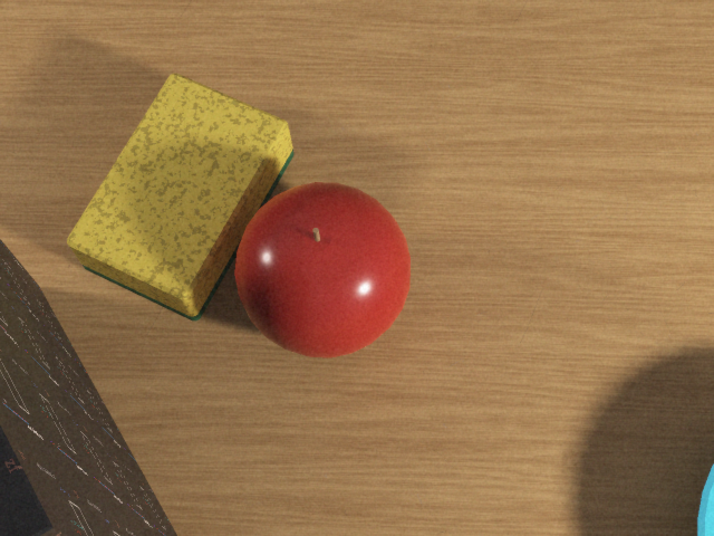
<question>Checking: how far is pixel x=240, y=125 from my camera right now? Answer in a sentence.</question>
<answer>The depth of pixel x=240, y=125 is 60.6 cm.</answer>
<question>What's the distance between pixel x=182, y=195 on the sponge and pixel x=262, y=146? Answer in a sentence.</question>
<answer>The Euclidean distance from pixel x=182, y=195 on the sponge to pixel x=262, y=146 measures 4.6 cm.</answer>
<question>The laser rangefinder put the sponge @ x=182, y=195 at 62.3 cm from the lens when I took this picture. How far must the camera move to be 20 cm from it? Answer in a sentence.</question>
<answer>It works out to 42.3 cm.</answer>
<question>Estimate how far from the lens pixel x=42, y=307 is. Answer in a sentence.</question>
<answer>Seen from the camera, pixel x=42, y=307 lies at a depth of 59.6 cm.</answer>
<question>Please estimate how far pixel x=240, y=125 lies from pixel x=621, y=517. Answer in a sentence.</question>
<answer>A string stretched from pixel x=240, y=125 to pixel x=621, y=517 would measure 27.6 cm.</answer>
